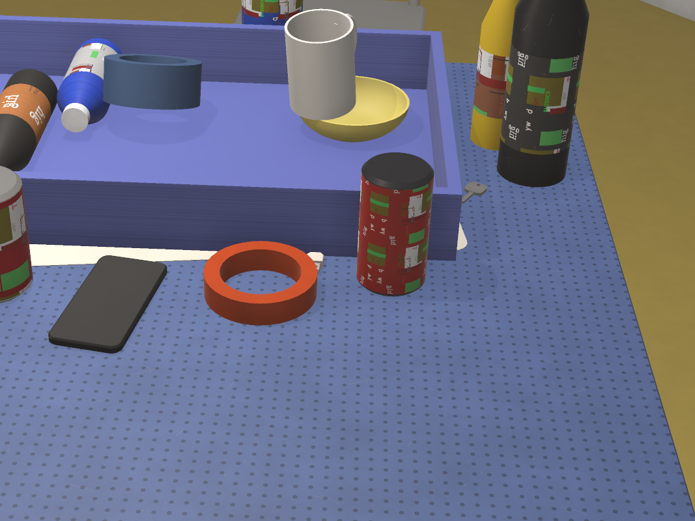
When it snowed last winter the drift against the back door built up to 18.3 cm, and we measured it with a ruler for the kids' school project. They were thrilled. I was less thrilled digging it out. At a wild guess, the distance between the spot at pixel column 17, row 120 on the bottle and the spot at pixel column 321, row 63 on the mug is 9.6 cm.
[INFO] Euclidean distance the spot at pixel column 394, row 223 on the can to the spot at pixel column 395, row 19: 189.8 cm
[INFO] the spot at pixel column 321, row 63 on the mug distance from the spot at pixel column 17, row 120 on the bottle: 32.9 cm
